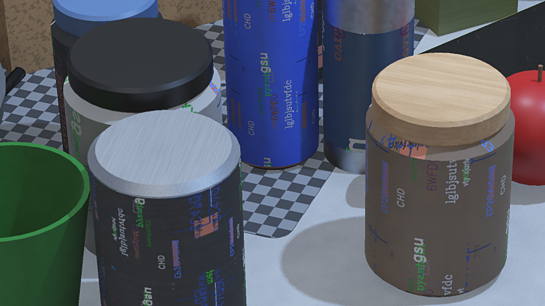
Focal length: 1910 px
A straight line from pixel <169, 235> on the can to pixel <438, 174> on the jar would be 14.1 cm long.
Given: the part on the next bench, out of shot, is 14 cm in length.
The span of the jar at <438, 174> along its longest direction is 12.8 cm.
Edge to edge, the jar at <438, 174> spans 7.5 cm.
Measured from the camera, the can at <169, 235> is 91.3 cm away.
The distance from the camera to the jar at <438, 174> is 95.9 cm.
